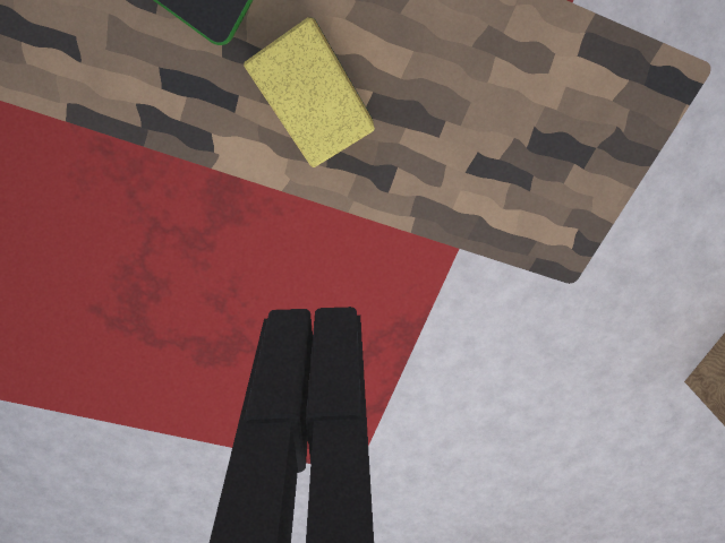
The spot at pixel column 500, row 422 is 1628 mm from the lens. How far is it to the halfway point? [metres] It works out to 0.814 metres.
